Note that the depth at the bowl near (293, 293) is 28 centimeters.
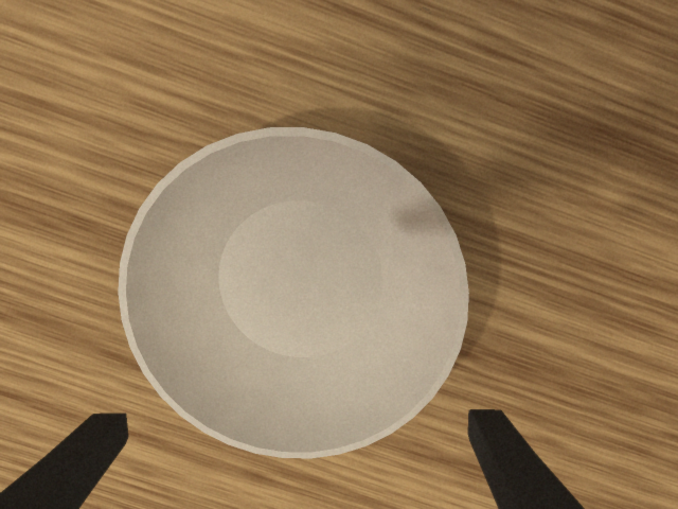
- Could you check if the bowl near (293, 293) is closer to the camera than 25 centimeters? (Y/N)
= N
